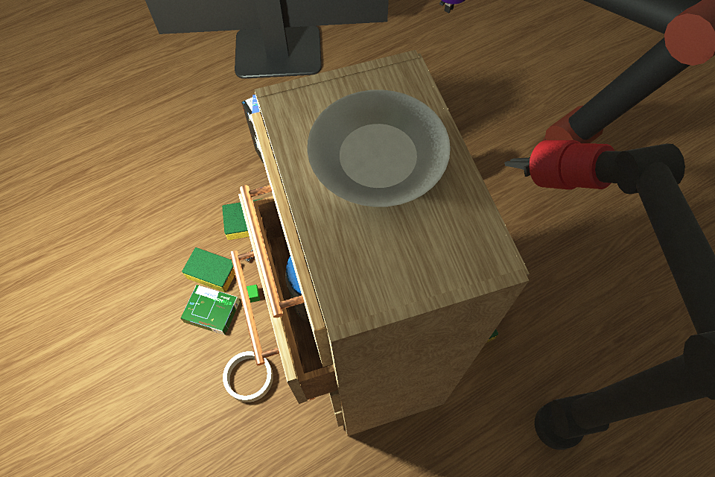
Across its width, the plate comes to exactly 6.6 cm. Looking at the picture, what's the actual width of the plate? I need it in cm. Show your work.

True size = 6.6 cm, as given
No estimate is needed, so the answer is 6.6 cm.
